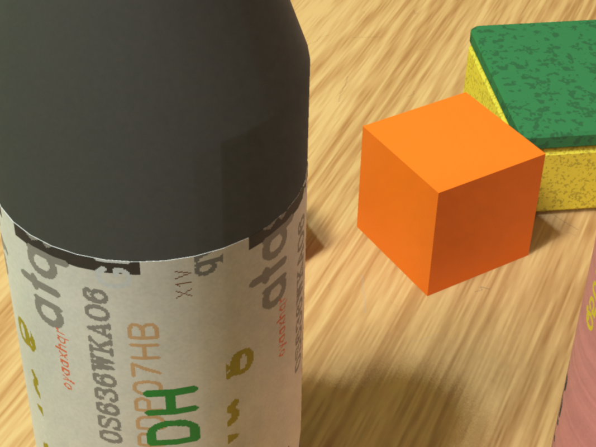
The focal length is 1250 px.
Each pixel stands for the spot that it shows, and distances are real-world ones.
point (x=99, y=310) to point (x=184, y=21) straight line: 0.06 metres.
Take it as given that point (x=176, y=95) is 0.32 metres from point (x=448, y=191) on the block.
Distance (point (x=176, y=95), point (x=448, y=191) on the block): 0.32 metres.
